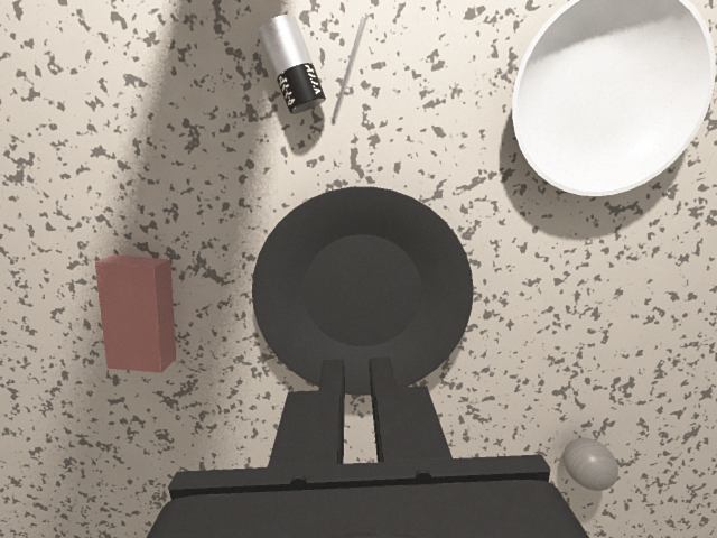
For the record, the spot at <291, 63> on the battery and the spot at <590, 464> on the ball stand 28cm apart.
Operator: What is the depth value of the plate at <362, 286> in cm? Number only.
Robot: 21
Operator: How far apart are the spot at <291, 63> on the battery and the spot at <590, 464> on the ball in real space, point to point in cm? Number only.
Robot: 28
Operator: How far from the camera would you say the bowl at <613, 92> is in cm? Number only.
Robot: 18.1
